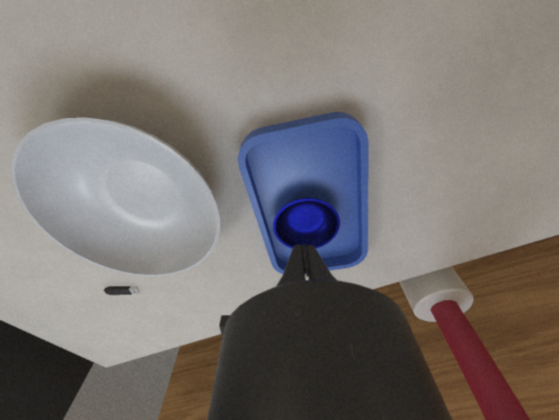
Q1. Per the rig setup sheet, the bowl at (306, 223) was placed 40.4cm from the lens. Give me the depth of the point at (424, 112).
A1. The camera is 31.1cm from the point at (424, 112).

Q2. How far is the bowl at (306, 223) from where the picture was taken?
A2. The camera is 40.4cm from the bowl at (306, 223).

